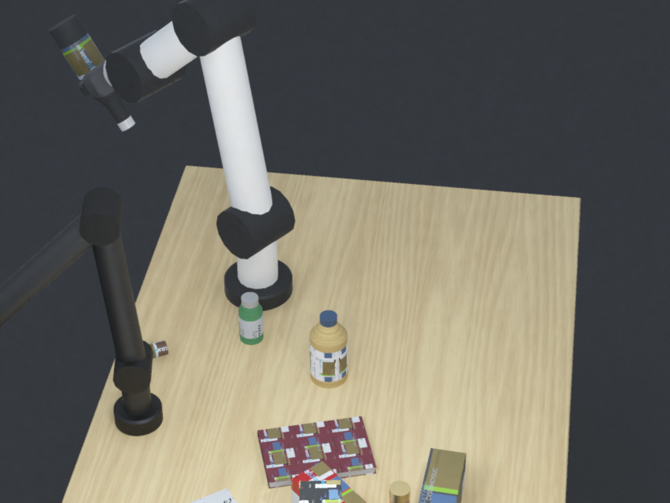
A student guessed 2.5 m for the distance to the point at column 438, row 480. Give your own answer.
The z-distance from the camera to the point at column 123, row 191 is 4.3 m.
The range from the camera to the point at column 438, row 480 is 2.6 m.
